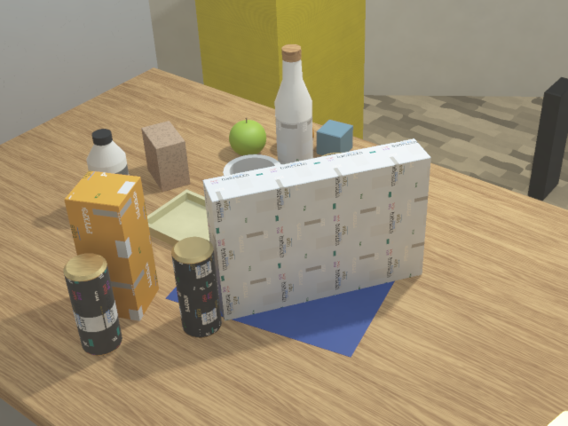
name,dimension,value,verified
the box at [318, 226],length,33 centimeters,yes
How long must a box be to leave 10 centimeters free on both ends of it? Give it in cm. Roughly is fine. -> 53 centimeters
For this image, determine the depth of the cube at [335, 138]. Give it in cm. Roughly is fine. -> Approximately 160 centimeters
